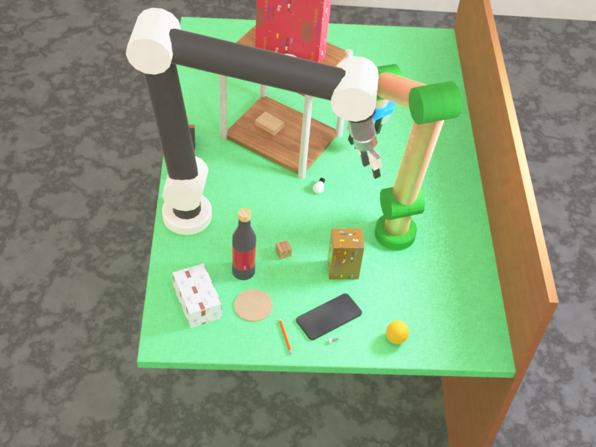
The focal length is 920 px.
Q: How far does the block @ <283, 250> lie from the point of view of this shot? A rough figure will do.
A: Maybe 240 cm.
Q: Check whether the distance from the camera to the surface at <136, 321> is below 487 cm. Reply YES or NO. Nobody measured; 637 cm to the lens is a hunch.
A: YES.
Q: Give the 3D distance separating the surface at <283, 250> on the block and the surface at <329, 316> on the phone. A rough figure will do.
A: About 22 cm, straight-line.
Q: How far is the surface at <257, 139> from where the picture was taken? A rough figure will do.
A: That's 268 cm.
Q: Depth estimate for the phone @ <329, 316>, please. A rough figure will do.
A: Approximately 230 cm.
